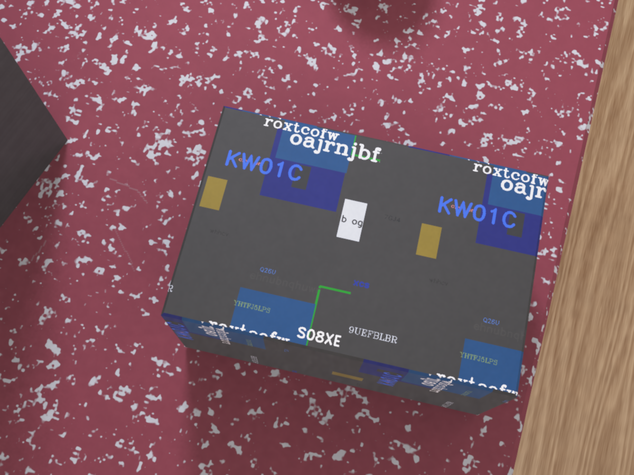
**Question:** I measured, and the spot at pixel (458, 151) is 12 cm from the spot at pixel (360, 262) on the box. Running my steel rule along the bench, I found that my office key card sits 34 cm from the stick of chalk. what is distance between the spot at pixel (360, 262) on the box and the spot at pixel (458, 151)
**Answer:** 12 cm

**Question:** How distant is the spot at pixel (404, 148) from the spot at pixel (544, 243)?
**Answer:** Roughly 10.5 cm

